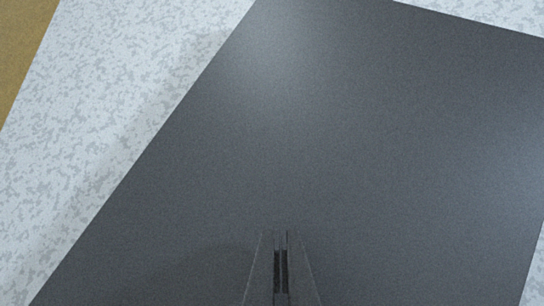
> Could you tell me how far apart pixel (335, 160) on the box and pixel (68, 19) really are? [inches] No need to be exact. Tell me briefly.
About 12 inches.
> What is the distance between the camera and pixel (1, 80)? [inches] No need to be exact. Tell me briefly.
Depth: 64 inches.
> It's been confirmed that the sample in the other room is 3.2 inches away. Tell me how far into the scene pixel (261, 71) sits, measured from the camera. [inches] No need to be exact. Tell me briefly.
6 inches from the camera.
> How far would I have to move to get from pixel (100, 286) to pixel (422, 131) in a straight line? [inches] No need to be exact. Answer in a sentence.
It comes to 6 inches.
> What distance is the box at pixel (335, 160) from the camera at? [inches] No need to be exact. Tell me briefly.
Looks like 5 inches.
